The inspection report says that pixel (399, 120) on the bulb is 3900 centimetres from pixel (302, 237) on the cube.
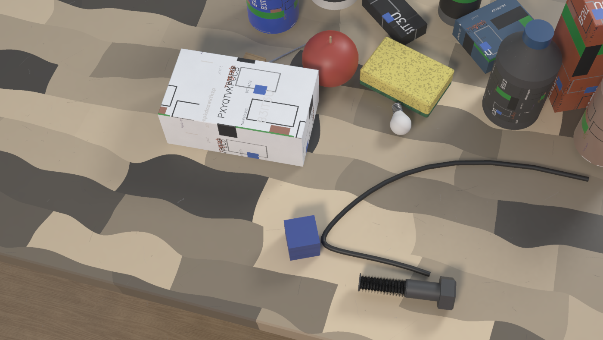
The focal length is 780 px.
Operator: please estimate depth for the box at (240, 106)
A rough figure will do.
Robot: ~87 centimetres
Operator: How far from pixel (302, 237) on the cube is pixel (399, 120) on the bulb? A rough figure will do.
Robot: 3900 centimetres can't be right. It looks like about 19 centimetres.
